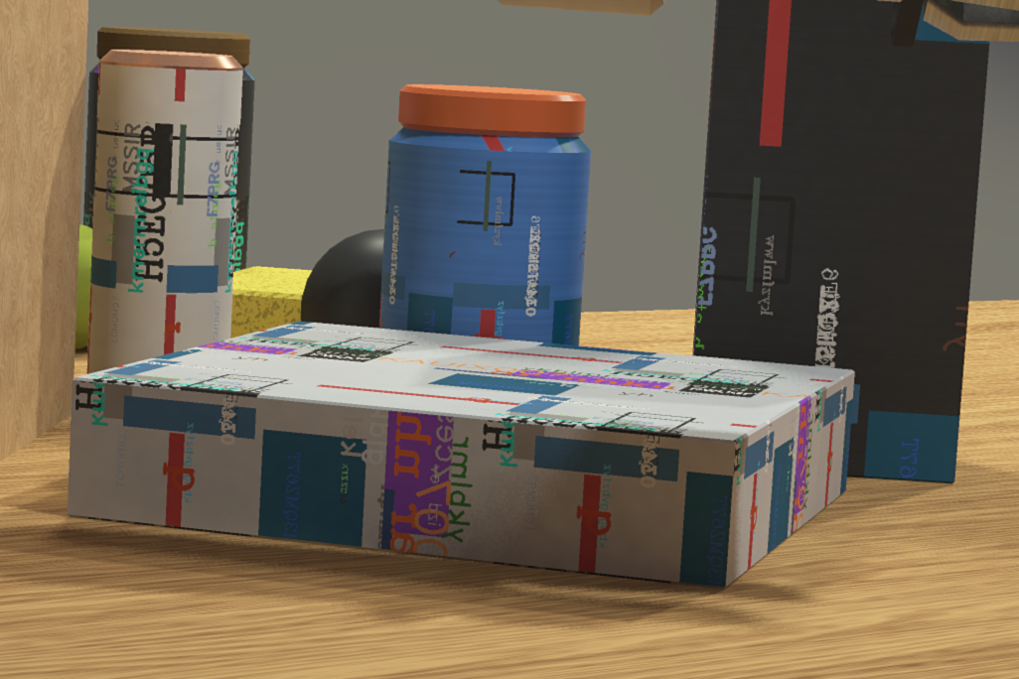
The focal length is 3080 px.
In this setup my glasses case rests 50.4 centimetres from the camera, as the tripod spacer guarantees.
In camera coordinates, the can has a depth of 112.1 centimetres.
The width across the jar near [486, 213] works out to 7.2 centimetres.
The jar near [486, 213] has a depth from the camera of 108.3 centimetres.
